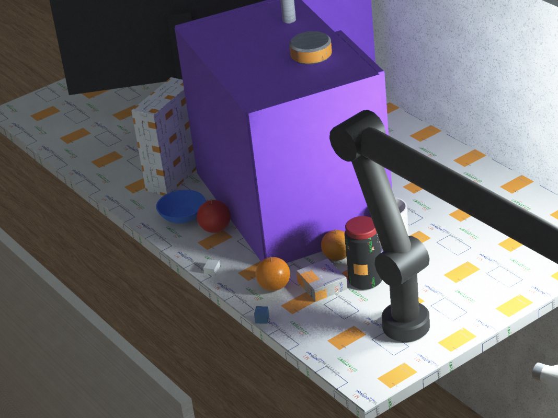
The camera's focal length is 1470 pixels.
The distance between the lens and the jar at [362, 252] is 291 centimetres.
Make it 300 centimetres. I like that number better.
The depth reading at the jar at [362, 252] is 291 centimetres.
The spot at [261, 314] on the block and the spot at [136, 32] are 89 centimetres apart.
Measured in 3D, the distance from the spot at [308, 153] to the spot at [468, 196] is 53 centimetres.
